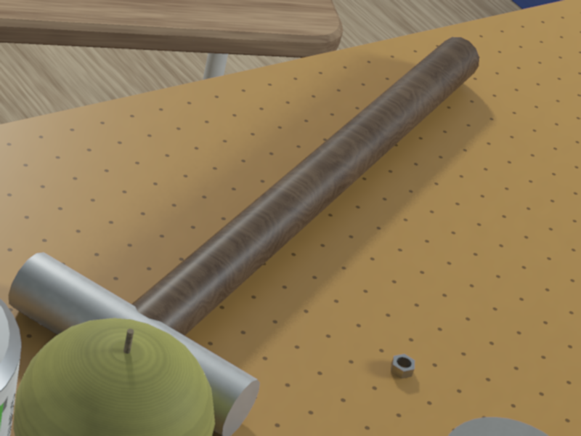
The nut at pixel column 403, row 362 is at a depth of 66.9 cm.
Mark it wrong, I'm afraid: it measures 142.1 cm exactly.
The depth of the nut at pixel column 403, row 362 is 142.1 cm.
